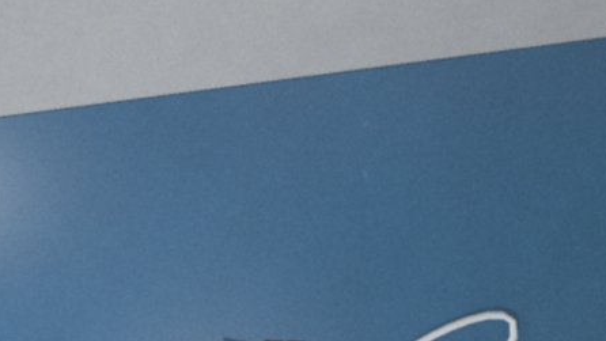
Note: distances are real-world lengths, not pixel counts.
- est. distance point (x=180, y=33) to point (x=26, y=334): 0.85 m
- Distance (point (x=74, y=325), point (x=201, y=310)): 0.08 m
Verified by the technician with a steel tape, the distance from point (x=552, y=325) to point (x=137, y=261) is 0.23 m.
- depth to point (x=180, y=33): 1.02 m
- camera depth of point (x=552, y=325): 0.26 m
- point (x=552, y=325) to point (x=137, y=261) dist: 0.23 m
